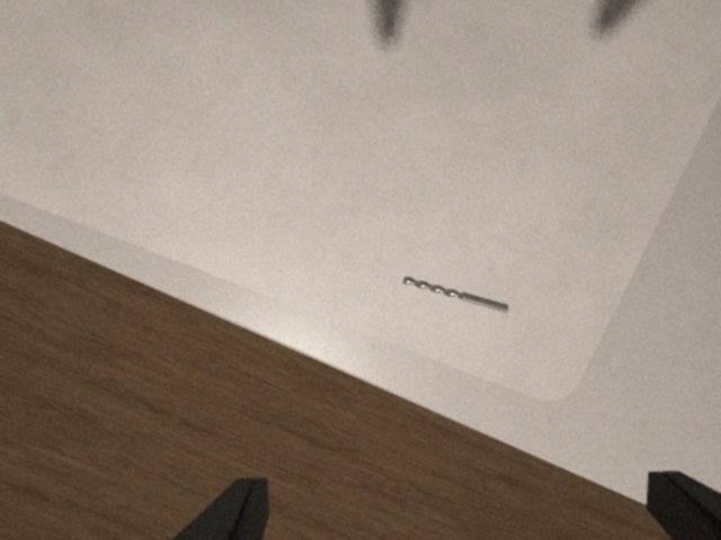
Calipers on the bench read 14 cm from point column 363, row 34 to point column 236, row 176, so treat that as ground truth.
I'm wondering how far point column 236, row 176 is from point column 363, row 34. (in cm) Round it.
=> 14
